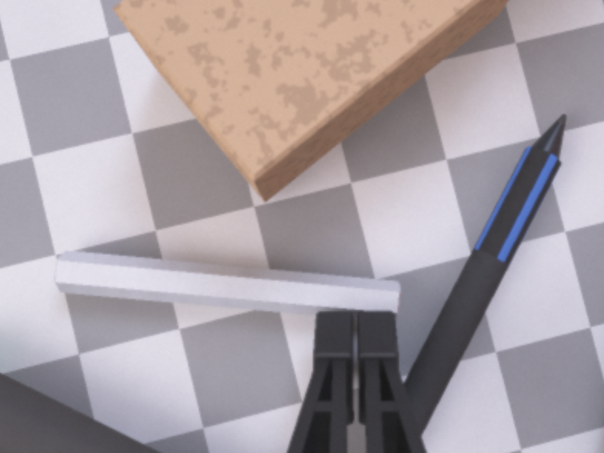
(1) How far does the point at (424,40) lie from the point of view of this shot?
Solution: ~119 mm.
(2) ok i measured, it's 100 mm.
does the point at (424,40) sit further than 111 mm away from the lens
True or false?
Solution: False.
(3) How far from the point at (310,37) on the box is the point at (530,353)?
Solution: ~70 mm.
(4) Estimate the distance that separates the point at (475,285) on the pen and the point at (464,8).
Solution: ~47 mm.
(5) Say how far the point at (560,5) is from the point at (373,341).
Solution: ~73 mm.
